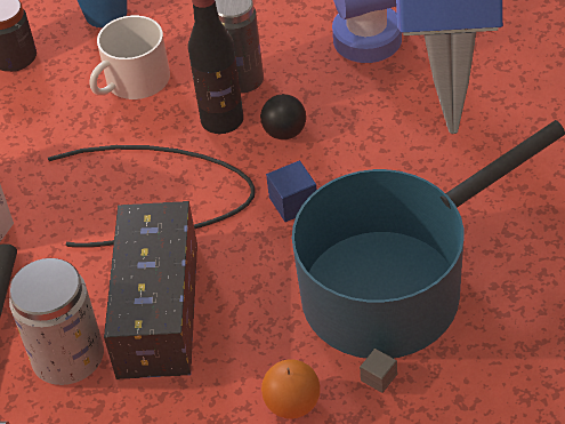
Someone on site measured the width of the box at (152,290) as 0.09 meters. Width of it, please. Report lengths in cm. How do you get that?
Physical size ≈ 9.0 cm (your figure)
No estimate is needed, so the answer is 9.0 cm.
